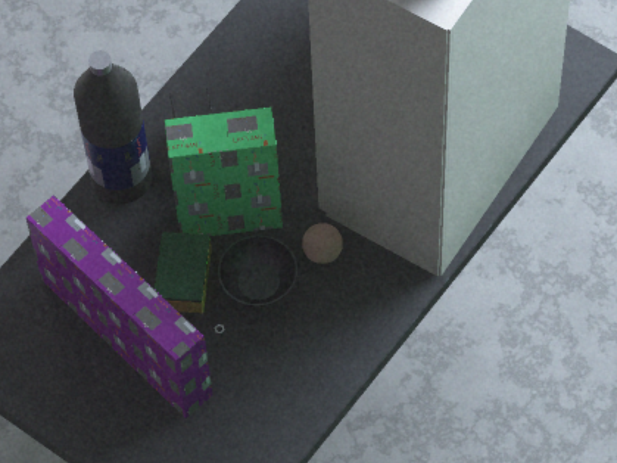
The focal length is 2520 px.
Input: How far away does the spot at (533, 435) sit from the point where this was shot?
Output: 4.14 m
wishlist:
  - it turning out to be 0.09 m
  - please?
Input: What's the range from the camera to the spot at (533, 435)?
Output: 4.14 m
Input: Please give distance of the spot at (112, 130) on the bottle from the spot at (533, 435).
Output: 1.07 m
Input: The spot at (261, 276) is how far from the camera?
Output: 3.53 m
